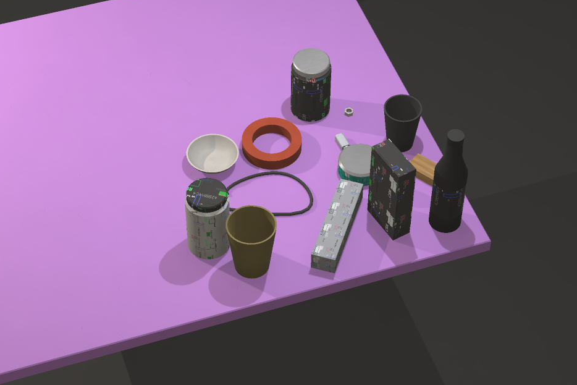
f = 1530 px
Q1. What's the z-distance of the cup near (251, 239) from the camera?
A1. 9 feet.

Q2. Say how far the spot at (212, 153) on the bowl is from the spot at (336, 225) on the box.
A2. 1 foot.

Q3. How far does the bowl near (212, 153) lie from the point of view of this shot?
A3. 10 feet.

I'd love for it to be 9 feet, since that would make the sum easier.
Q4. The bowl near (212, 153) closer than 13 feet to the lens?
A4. Yes.

